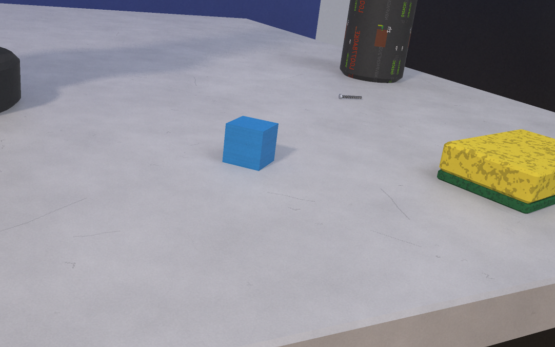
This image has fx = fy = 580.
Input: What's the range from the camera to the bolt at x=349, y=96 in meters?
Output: Seen from the camera, the bolt at x=349, y=96 lies at a depth of 0.588 m.
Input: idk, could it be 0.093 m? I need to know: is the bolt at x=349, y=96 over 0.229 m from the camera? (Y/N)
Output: Y
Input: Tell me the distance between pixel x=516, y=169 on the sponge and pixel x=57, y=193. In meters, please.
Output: Going straight from pixel x=516, y=169 on the sponge to pixel x=57, y=193 covers 0.254 m.
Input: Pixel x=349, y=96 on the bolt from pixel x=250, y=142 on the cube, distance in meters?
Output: Taking depth into account, pixel x=349, y=96 on the bolt and pixel x=250, y=142 on the cube are 0.257 m apart.
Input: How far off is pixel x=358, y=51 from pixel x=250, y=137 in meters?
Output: Taking depth into account, pixel x=250, y=137 and pixel x=358, y=51 are 0.376 m apart.
